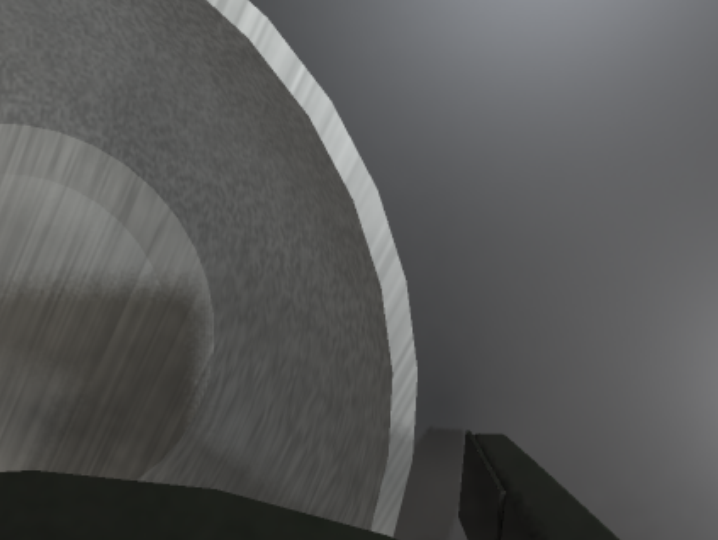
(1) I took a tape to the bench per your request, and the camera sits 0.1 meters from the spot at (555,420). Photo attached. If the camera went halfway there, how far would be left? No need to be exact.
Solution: That would be 0.05 meters.
